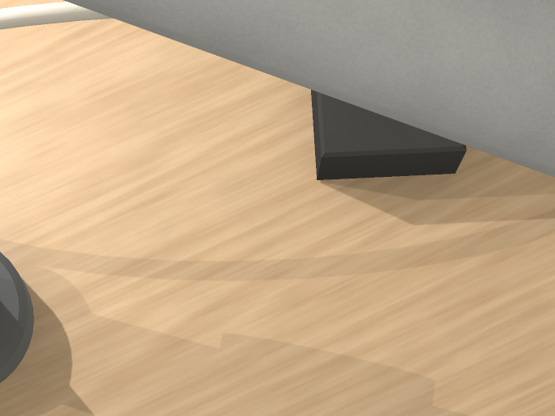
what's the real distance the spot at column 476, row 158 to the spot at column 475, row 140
It's about 21.3 inches.

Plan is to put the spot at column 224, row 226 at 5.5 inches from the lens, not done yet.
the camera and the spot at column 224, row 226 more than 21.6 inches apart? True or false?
true

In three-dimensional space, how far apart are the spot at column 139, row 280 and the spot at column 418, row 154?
It's about 6.5 inches.

